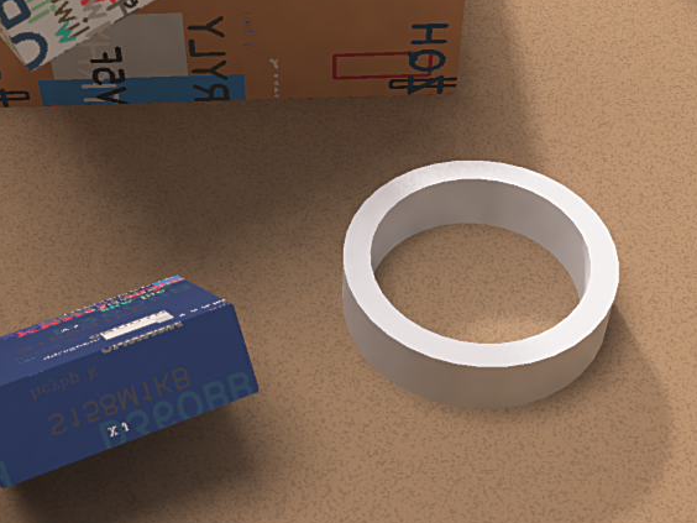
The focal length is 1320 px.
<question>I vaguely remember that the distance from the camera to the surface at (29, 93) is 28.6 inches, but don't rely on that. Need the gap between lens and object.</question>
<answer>21.1 inches</answer>
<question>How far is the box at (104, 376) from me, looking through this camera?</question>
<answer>14.9 inches</answer>
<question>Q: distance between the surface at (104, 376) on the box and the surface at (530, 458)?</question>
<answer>5.7 inches</answer>
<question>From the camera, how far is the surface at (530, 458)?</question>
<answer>17.1 inches</answer>
